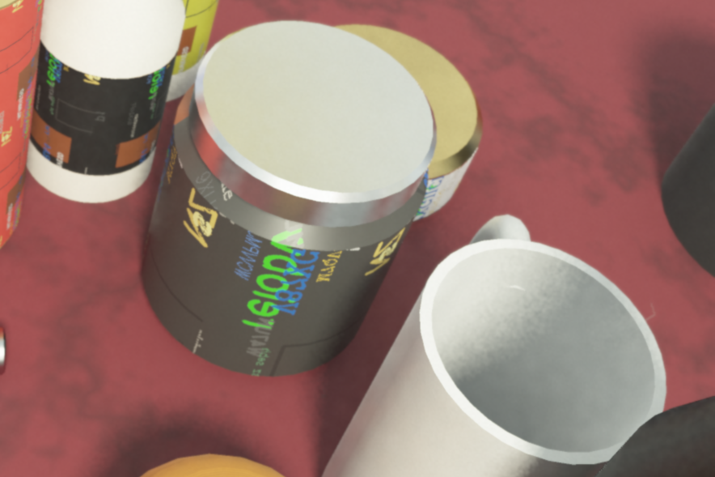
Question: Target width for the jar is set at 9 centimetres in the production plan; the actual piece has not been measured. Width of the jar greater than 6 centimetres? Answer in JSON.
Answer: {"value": true}

